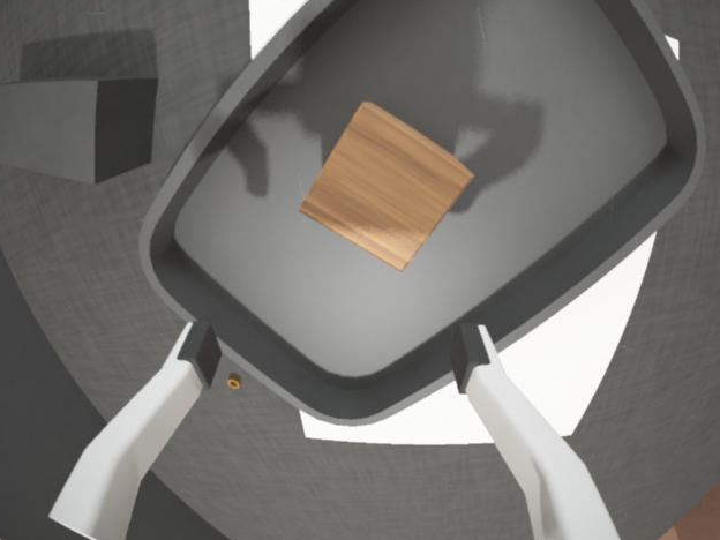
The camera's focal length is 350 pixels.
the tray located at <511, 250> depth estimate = 0.181 m
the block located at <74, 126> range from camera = 0.122 m
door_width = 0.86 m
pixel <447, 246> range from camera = 0.184 m
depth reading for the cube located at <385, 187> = 0.125 m
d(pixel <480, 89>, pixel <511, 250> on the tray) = 0.088 m
